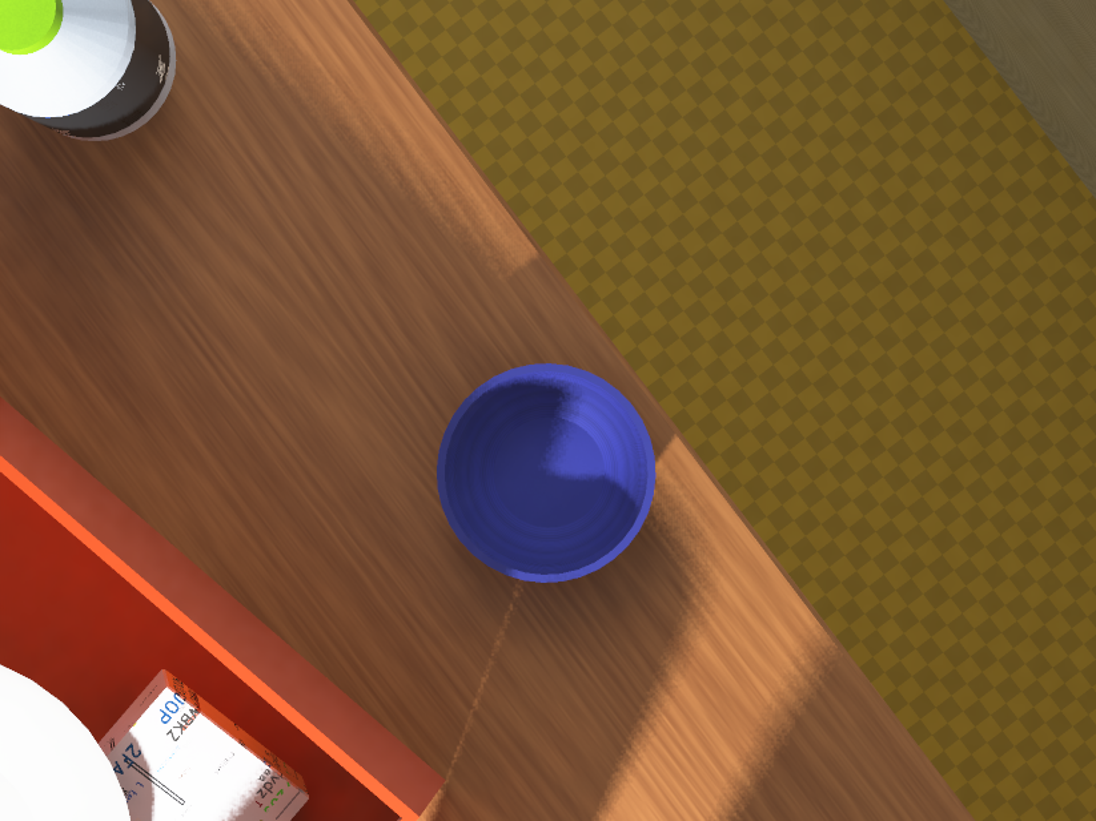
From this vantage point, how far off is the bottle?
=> Its depth is about 110.8 cm.
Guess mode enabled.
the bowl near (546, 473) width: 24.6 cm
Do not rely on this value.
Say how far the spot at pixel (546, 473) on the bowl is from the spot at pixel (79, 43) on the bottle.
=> Roughly 25.1 cm in a straight line.
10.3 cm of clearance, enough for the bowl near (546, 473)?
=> Yes
